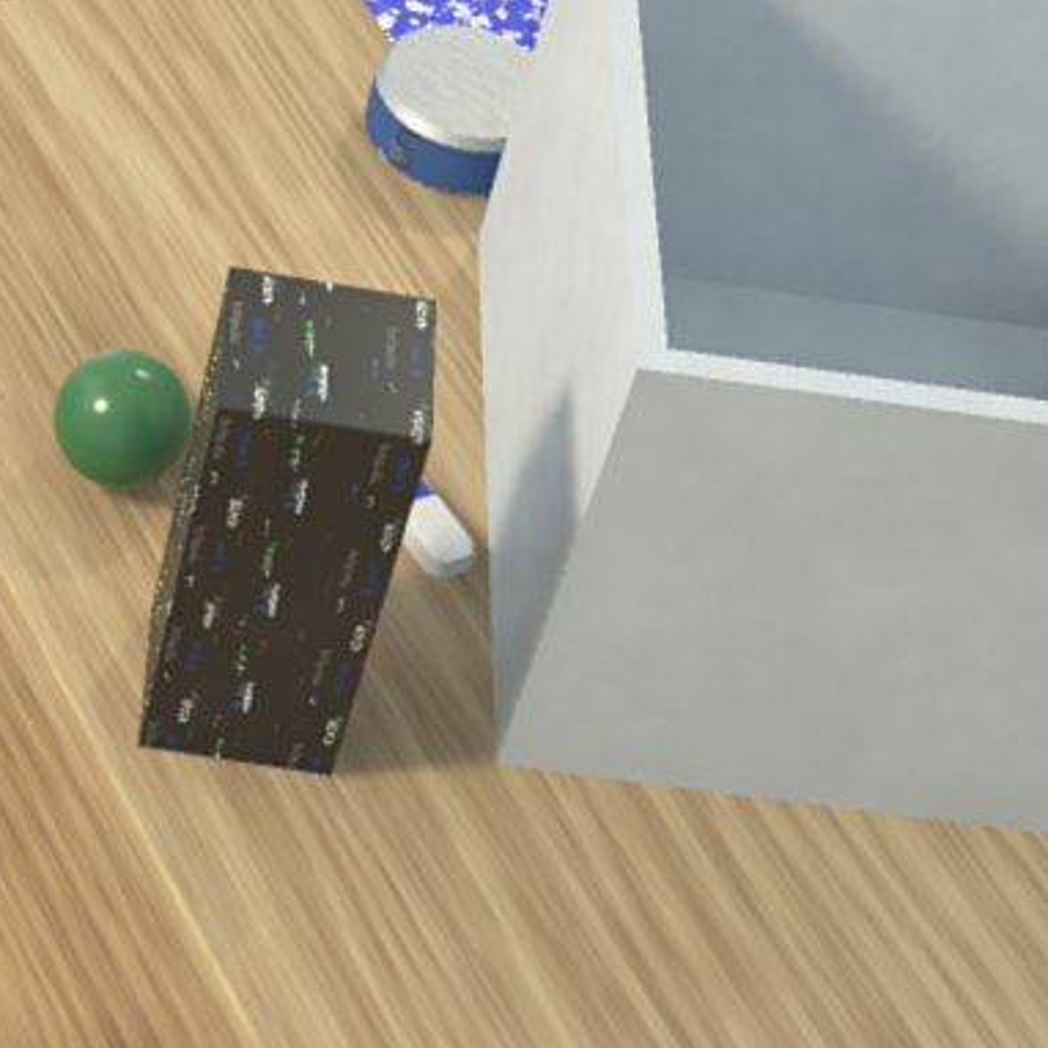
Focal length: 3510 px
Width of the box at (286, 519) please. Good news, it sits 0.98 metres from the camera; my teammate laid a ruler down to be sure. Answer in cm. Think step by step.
Depth = 98.0 cm, as given
Edge pixels: (176, 498), (398, 548)
Span in pixels = √((398 − 176)² + (548 − 498)²) = 228 px
True span = depth × span in pixels ÷ focal length = 98.0 × 228 ÷ 3510 = 6.4 cm
